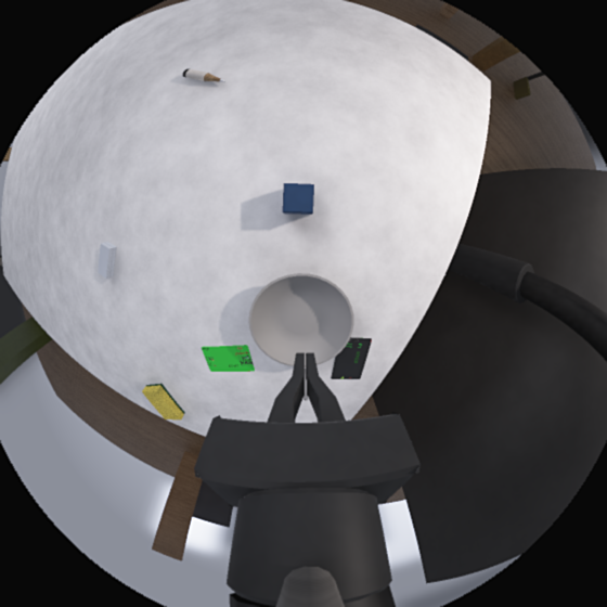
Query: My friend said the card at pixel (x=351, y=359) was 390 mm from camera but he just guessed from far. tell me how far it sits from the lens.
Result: 323 mm
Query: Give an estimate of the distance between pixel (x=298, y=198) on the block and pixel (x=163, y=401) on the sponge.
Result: 463 mm
